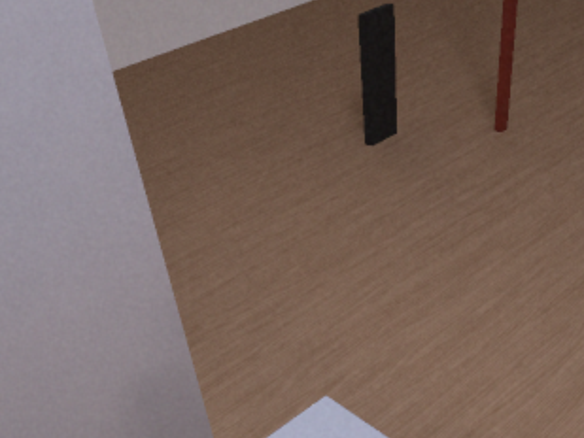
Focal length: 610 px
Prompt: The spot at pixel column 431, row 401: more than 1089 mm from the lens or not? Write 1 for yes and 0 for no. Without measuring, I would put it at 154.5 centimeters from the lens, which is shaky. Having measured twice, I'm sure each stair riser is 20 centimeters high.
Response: 1

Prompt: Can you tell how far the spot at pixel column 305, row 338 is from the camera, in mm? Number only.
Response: 1618

